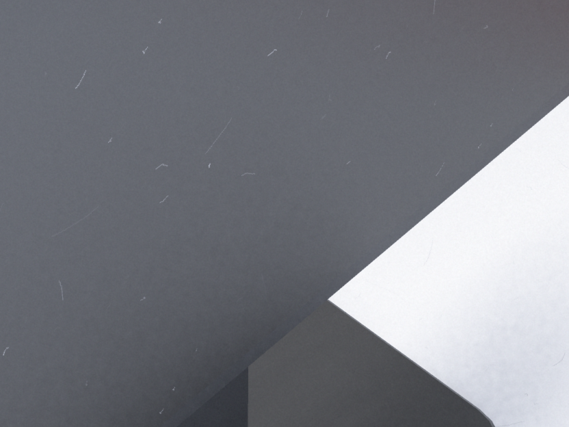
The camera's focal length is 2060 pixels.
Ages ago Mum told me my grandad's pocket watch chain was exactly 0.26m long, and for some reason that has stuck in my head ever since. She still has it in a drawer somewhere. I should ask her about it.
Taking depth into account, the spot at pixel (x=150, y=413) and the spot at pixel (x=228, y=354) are 0.044m apart.
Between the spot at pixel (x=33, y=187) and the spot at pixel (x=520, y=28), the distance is 0.29m.
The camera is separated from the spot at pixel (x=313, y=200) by 0.811m.
